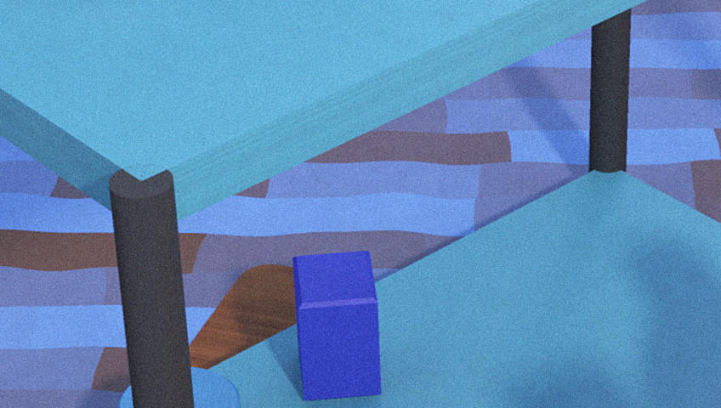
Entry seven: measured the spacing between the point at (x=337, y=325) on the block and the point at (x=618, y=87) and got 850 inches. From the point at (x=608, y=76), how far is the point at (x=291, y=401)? about 7.9 inches
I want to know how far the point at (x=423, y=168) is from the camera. about 40.1 inches
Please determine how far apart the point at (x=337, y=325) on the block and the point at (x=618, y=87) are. I think there's been a mix-up: it looks like 7.4 inches, not 850 inches.
